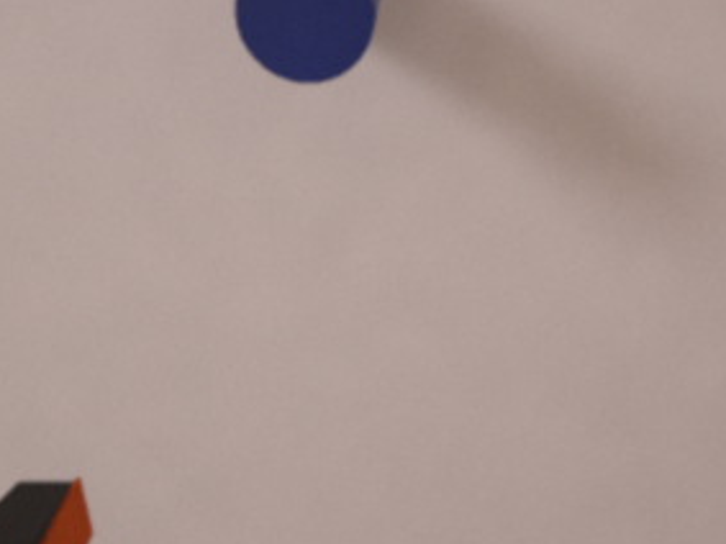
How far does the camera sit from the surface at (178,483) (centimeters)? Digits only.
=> 35.6
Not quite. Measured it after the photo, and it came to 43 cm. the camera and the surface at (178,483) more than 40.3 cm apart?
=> yes
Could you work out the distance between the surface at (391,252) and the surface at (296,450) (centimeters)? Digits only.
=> 12.3
